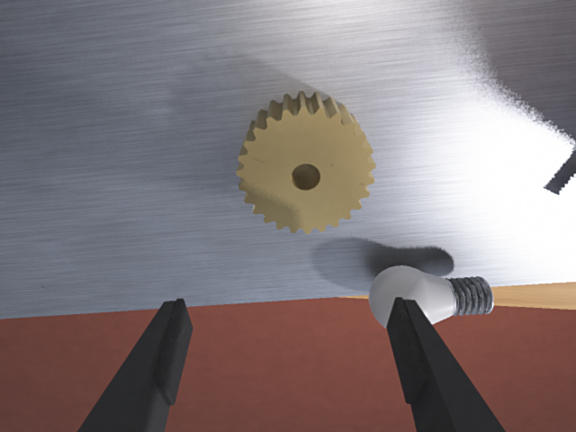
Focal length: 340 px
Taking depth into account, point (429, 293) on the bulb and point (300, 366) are 152 cm apart.
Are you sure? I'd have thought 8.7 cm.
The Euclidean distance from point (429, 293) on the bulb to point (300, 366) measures 152 cm.
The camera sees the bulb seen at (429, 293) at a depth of 14.1 cm.
